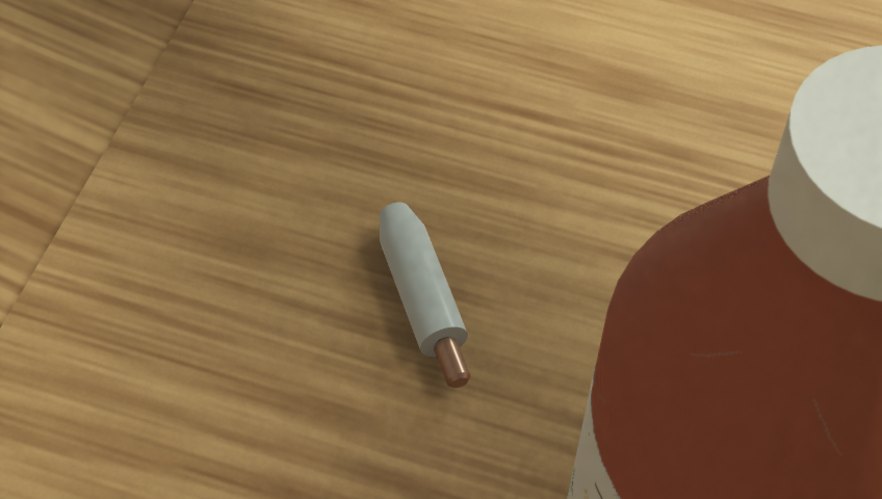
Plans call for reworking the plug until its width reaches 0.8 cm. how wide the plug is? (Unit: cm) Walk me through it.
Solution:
Distance from the camera ≈ 36.0 cm
Endpoints: (404, 304), (448, 286)
Size in pixels = √((448 - 404)² + (304 - 286)²) = 48 px
Focal length ≈ 1620 px
True size = distance from the camera · size in pixels / focal length = 36.0 · 48 / 1620 = 1.1 cm
